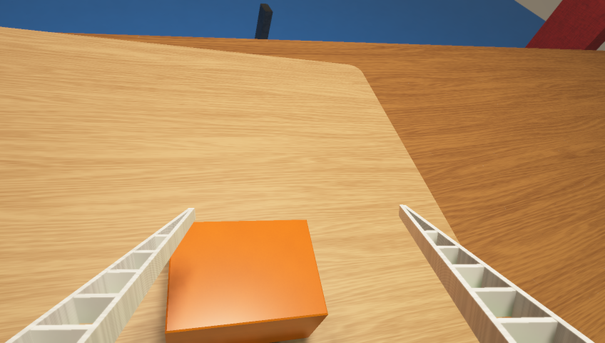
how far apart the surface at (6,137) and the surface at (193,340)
Roughly 222 millimeters.

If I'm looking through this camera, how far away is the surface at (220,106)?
About 354 millimeters from the camera.

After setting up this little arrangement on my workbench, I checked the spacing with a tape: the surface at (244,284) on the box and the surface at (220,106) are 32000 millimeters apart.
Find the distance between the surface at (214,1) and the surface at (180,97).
About 2186 millimeters apart.

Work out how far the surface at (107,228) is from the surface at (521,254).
About 359 millimeters.

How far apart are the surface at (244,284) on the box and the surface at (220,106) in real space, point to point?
About 214 millimeters, going by the photo. Is 32000 millimeters a typo?

